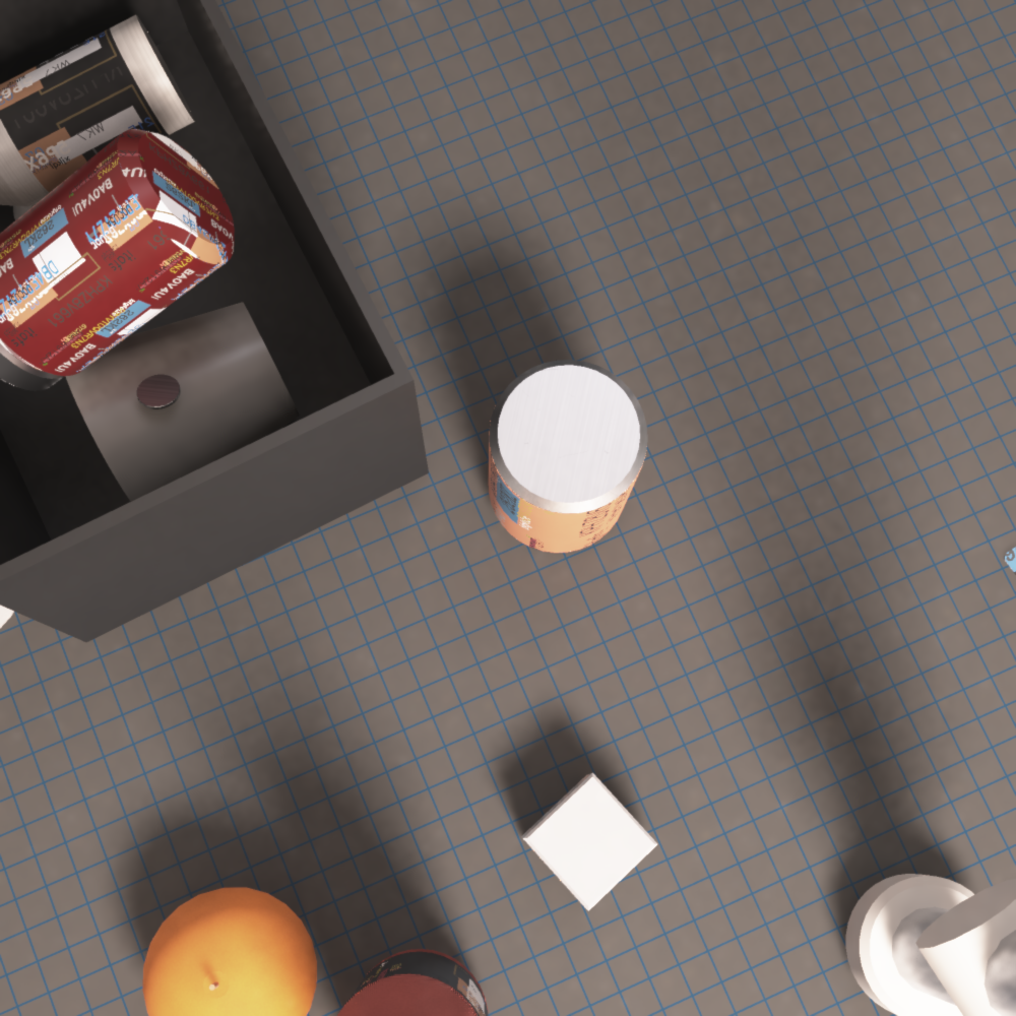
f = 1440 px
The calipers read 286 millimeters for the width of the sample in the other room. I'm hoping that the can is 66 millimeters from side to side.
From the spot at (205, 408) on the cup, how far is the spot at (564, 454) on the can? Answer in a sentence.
Measured point to point, the spot at (205, 408) on the cup and the spot at (564, 454) on the can are 177 millimeters apart.
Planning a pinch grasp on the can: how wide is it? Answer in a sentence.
Measured across, the can comes to 72 millimeters.
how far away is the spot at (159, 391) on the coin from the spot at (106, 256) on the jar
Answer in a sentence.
The direct distance between the spot at (106, 256) on the jar and the spot at (159, 391) on the coin works out to 86 millimeters.
